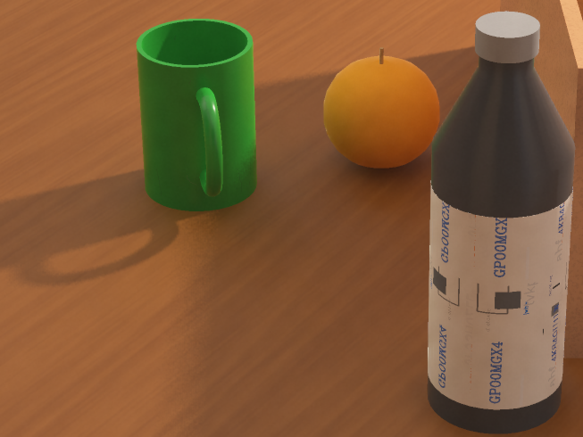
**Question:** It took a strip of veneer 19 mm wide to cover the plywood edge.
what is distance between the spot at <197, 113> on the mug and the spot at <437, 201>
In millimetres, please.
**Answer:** 253 mm.

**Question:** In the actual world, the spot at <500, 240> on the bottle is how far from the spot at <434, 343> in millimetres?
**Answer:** 81 mm.

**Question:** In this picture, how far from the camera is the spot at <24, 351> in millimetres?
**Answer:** 1116 mm.

